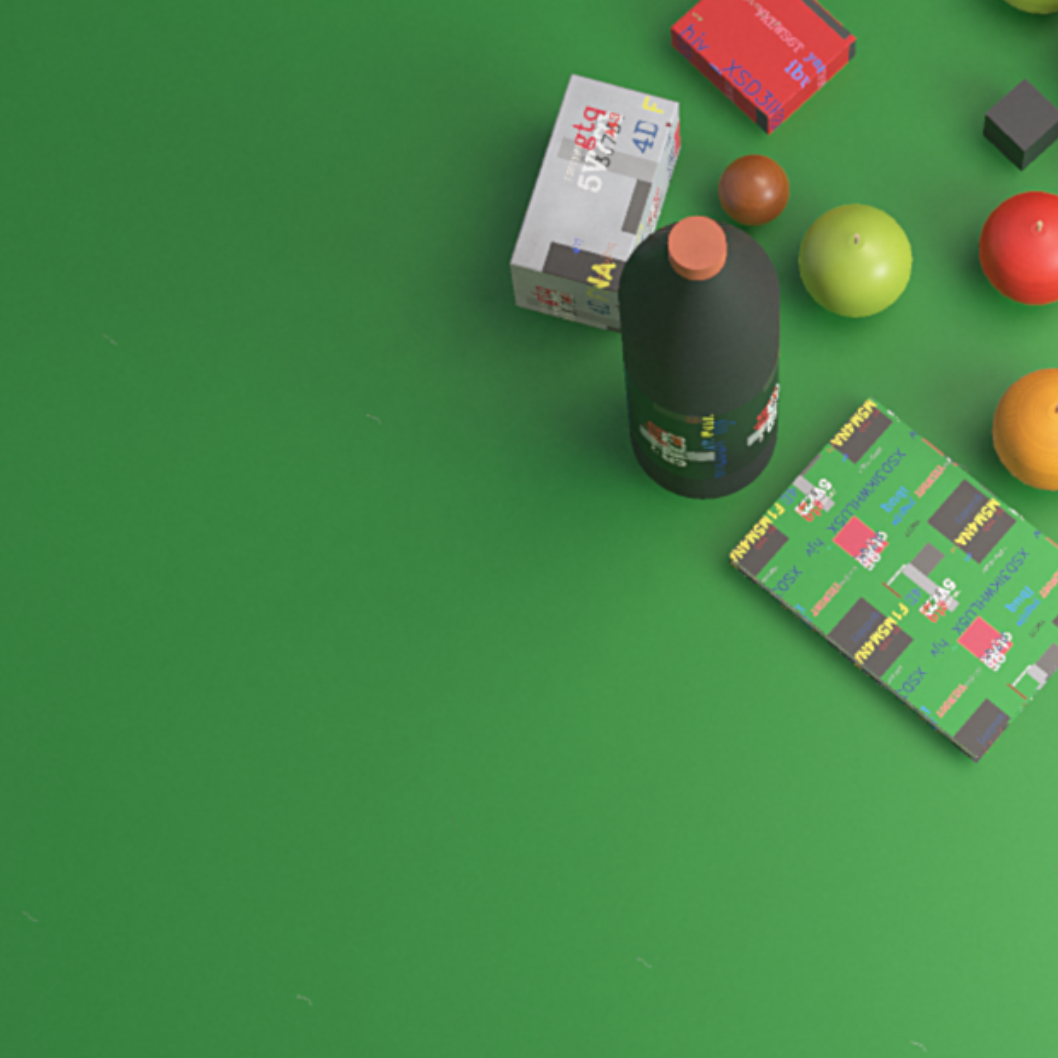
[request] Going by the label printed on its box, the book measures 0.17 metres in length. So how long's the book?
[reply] 0.17 metres.
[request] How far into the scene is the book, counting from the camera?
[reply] About 2.24 metres.
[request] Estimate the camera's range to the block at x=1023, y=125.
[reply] About 2.3 metres.
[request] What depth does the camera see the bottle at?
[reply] About 2.05 metres.
